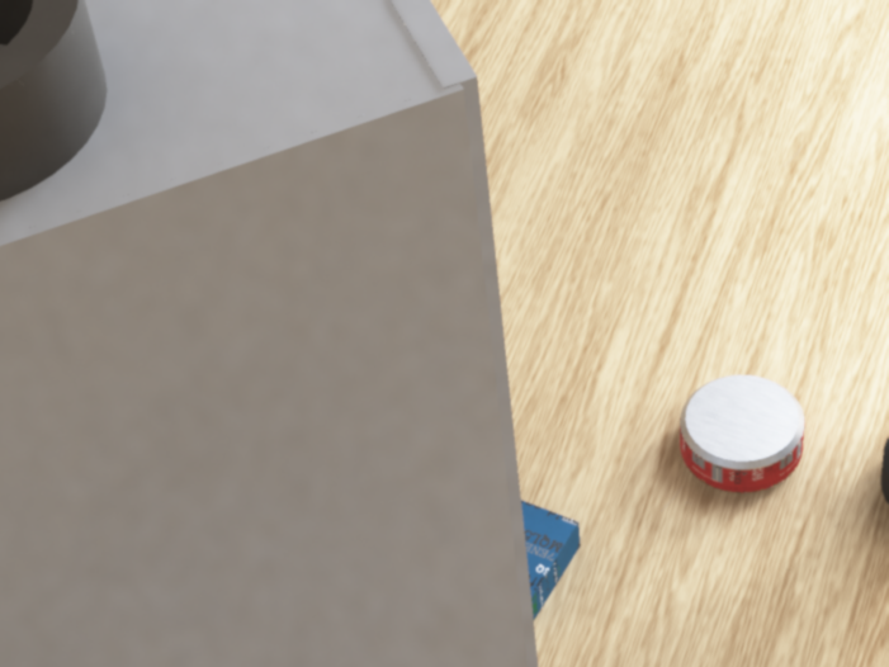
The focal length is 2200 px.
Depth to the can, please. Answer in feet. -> 5 feet
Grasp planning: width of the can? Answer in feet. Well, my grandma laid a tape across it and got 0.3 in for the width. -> Roughly 0.3 feet. The 0.3 in figure must have the wrong number or unit.
